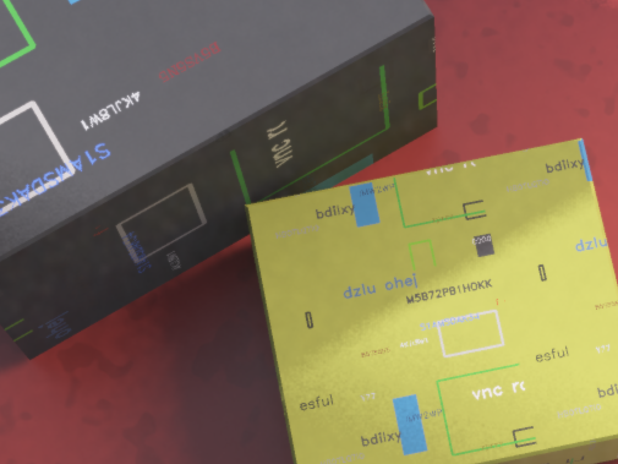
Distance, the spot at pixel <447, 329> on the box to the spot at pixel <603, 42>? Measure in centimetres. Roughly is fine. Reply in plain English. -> I get 10 centimetres.
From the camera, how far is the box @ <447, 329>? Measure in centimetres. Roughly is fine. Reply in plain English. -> It's 51 centimetres away.
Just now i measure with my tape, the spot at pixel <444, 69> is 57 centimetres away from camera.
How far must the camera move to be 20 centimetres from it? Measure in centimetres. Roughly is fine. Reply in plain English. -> Going by the figure you gave, it's 37 centimetres.
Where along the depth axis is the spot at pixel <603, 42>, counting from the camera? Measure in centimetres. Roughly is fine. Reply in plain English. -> That's 57 centimetres.
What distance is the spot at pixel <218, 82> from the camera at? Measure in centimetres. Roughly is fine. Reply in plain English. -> 49 centimetres.
